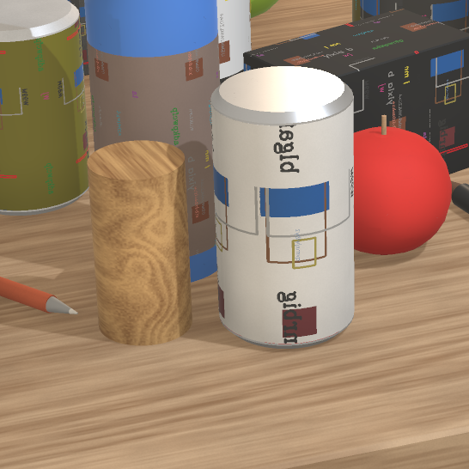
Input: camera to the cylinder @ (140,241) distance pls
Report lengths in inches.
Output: 33.2 inches
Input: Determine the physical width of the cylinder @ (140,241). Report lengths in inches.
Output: 1.8 inches
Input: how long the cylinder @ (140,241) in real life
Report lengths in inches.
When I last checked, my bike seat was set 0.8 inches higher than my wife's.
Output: 3.9 inches
